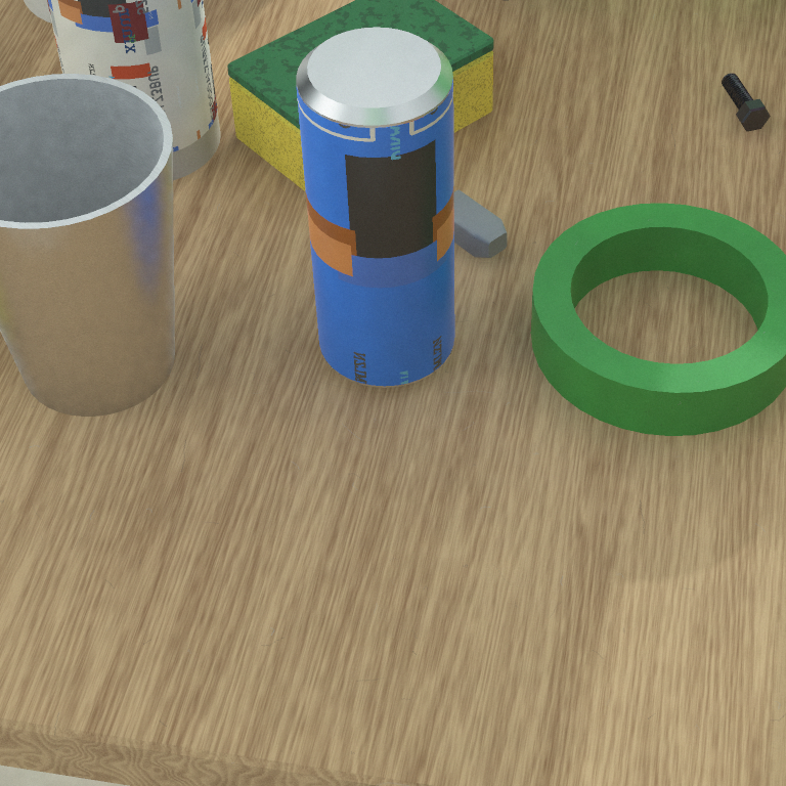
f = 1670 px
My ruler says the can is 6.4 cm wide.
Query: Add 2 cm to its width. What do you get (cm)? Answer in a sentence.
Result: Going by the figure you gave, it's 8.4 cm.
